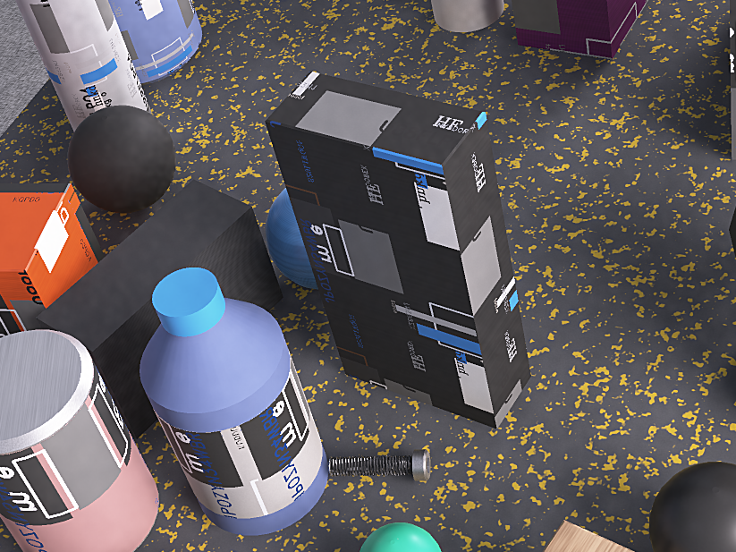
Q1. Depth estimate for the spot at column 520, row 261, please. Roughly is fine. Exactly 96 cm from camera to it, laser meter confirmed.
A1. 96 cm

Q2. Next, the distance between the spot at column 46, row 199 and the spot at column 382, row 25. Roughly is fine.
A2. Approximately 38 cm

